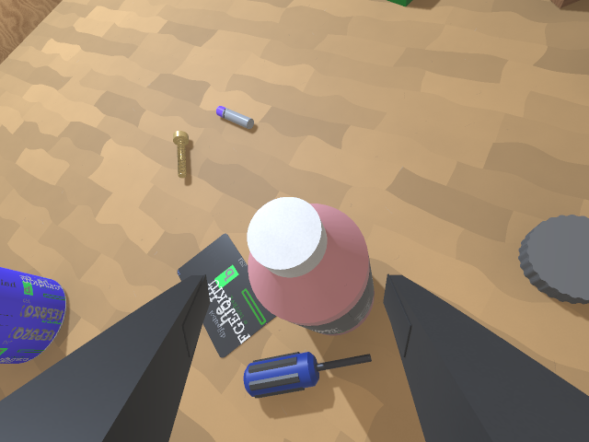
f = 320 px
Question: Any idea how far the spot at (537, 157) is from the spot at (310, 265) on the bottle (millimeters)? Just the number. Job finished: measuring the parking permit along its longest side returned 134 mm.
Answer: 213

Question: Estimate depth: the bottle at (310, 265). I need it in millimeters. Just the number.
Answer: 122

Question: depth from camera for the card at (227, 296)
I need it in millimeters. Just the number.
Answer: 250

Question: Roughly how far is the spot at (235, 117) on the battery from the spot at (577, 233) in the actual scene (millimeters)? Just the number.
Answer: 282

